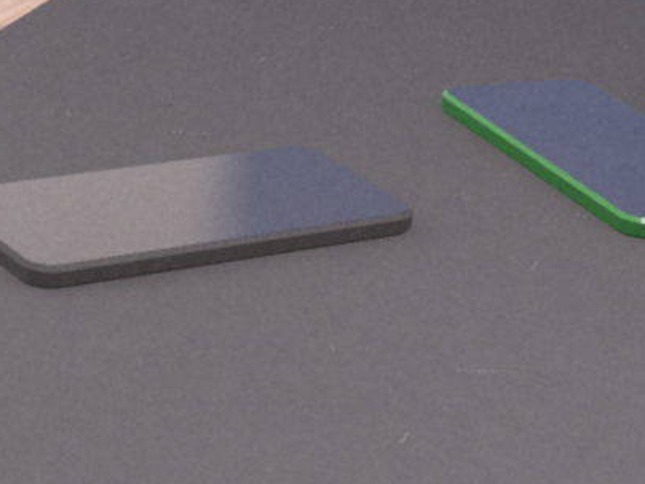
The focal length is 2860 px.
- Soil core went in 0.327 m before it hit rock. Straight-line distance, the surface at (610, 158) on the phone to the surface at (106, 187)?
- My estimate is 0.2 m.
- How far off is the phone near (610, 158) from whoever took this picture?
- Around 1.08 m.
